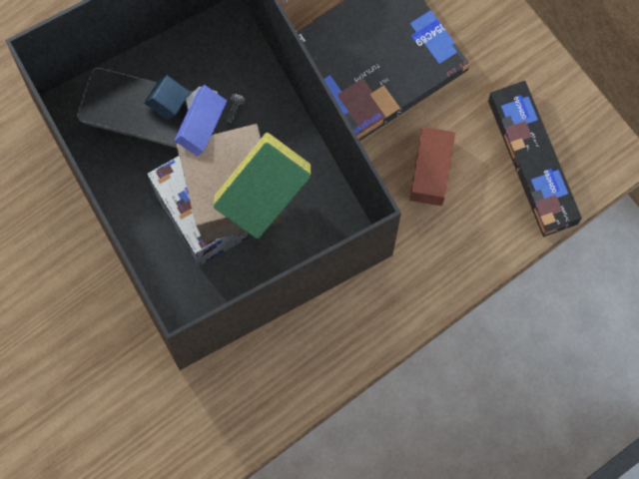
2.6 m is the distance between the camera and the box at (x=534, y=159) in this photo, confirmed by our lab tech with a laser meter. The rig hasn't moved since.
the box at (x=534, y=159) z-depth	2.6 m
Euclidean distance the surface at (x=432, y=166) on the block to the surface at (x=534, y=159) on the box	0.14 m
